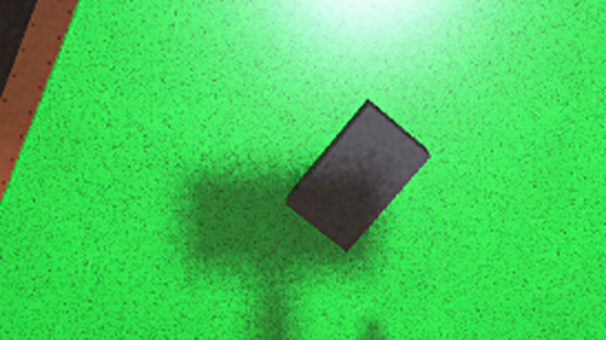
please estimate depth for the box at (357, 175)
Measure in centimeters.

I'd estimate 43.7 cm.

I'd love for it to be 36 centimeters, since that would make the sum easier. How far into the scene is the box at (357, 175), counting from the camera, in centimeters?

The box at (357, 175) sits about 43.7 cm away.

